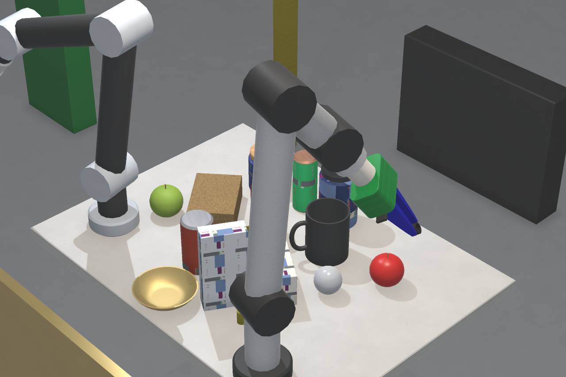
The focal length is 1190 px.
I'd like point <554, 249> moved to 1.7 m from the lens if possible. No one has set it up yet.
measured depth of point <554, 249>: 3.46 m
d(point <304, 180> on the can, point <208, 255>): 0.37 m
